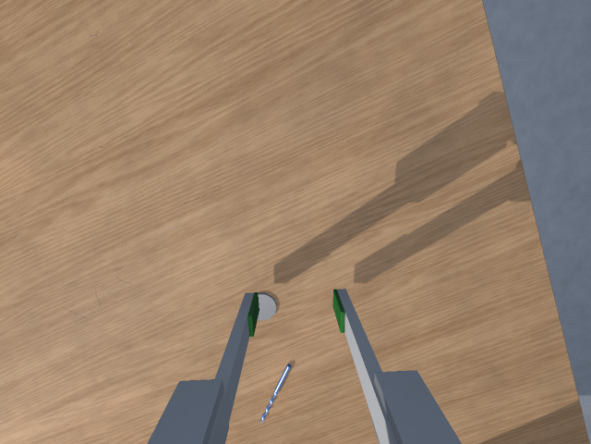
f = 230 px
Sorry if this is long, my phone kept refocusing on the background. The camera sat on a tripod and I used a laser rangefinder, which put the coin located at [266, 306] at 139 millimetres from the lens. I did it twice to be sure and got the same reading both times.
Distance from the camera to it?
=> 139 millimetres.
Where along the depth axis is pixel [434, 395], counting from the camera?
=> The depth is 155 millimetres.
